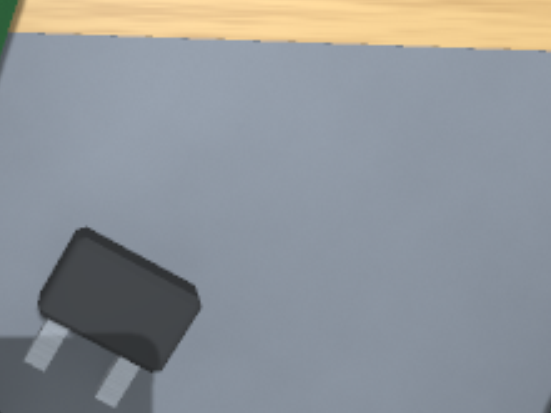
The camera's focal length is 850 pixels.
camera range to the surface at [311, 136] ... 230mm
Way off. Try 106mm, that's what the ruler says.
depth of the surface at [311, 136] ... 106mm
